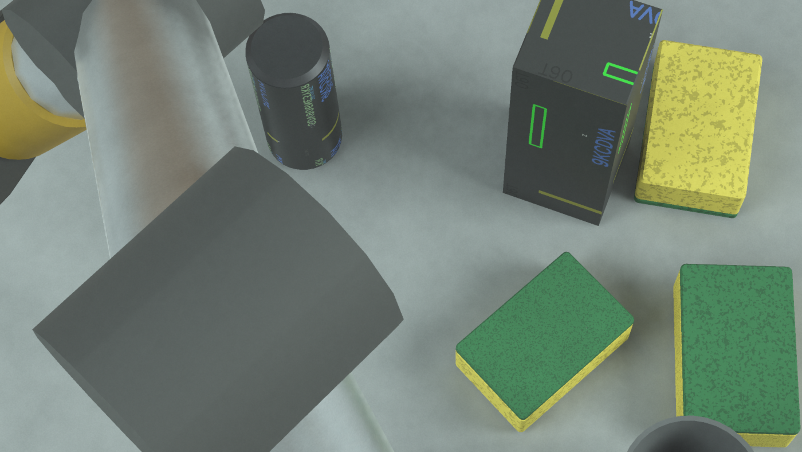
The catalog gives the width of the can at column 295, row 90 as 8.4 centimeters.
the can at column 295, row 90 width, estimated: 8.4 centimeters
